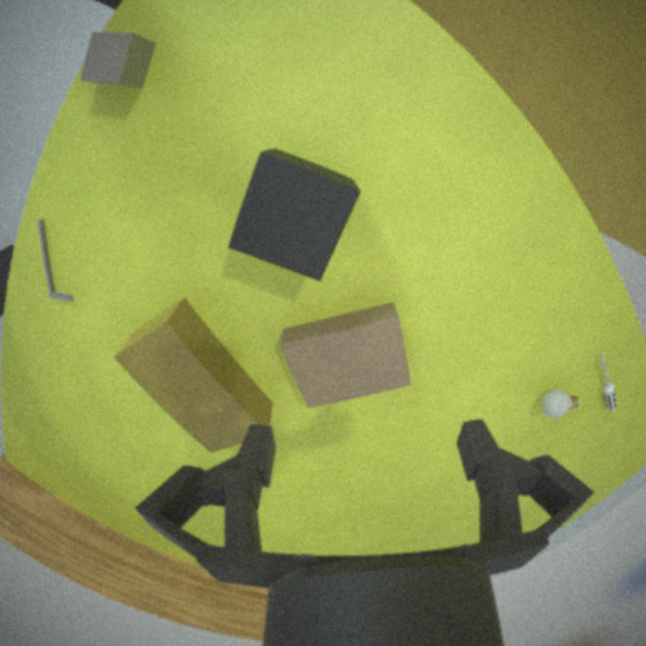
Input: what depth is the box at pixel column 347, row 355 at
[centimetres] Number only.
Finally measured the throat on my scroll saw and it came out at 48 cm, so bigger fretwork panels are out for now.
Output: 22.7
